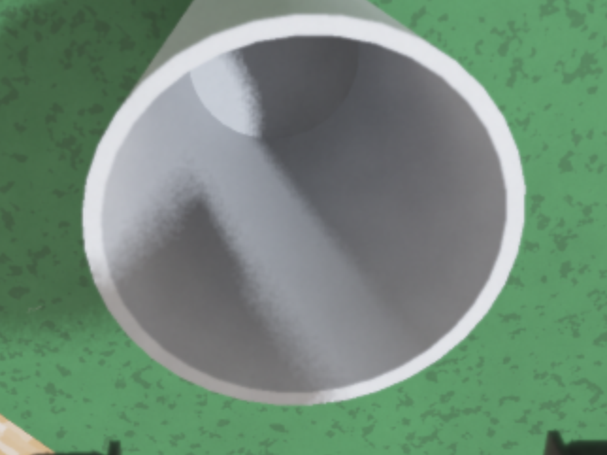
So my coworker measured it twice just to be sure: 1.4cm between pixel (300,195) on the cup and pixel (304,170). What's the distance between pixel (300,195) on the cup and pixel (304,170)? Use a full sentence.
The segment joining pixel (300,195) on the cup and pixel (304,170) has a length of 1.4cm.
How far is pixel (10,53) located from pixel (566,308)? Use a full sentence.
The direct distance between pixel (10,53) and pixel (566,308) works out to 23.9cm.
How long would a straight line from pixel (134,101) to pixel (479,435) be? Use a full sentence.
The Euclidean distance from pixel (134,101) to pixel (479,435) measures 27.4cm.
